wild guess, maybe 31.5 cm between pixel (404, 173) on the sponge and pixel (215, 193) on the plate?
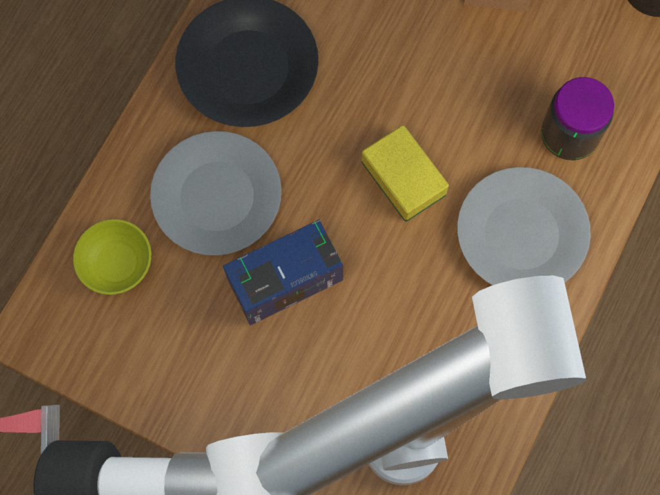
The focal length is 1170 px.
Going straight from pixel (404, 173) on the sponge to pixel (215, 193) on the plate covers 24.9 cm.
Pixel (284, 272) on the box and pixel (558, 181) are 38 cm apart.
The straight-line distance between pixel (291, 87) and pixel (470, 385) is 77.7 cm.
